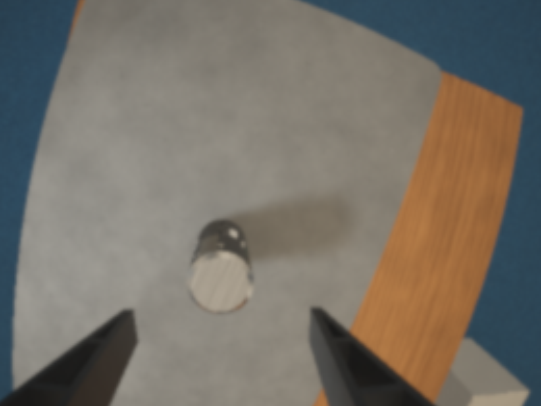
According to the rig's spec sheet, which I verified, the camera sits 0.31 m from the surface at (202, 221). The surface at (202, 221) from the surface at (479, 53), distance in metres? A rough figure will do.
1.11 m
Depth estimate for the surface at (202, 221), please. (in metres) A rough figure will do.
0.31 m
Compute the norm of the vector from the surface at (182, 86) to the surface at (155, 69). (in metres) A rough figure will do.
0.03 m
